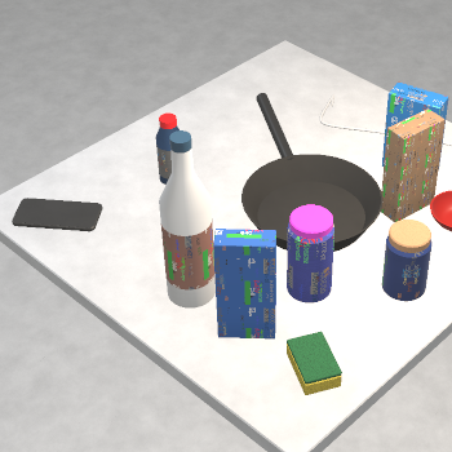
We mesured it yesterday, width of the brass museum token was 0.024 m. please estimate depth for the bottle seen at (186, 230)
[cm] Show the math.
Actual size ~ 7.5 cm
Edges: (160, 220), (211, 218)
Apparent size = sqrt((211 - 160)**2 + (220 - 218)**2) = 51 px
Focal length ~ 1000 px
Distance = focal length * actual size / apparent size = 1000 * 7.5 / 51 = 147.1 cm
